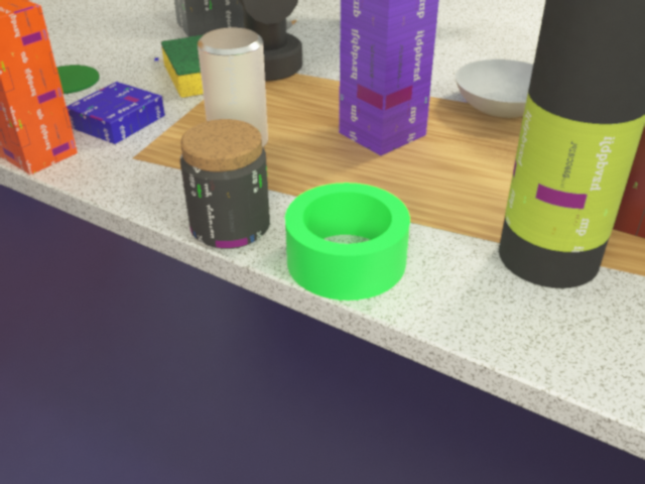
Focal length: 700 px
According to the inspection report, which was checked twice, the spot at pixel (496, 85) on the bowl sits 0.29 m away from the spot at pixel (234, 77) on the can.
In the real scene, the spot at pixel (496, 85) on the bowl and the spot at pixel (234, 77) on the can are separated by 0.29 m, point to point.
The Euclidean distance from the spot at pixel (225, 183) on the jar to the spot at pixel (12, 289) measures 1.107 m.
